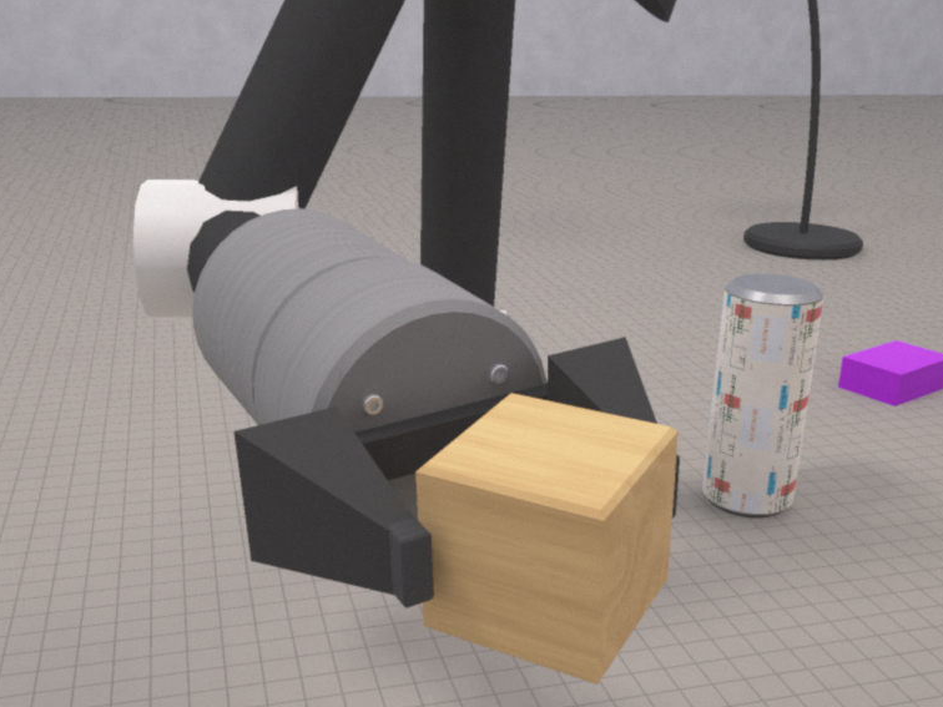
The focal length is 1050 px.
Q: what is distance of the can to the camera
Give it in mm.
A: 581 mm
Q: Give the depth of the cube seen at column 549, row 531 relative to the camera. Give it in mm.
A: 194 mm
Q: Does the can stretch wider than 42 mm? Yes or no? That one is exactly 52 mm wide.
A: yes
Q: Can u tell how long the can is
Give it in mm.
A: 140 mm
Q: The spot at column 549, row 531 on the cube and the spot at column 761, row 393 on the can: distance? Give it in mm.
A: 418 mm
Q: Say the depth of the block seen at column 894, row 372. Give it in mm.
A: 788 mm
